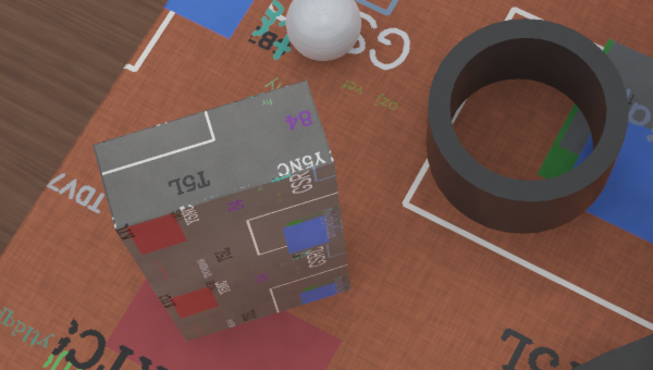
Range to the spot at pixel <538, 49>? About 66.3 cm.
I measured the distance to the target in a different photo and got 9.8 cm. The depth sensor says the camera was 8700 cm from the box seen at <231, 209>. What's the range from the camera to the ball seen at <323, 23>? About 67.3 cm.
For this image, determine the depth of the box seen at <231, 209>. That 8700 cm doesn't fit this picture. I'd estimate 51 cm.
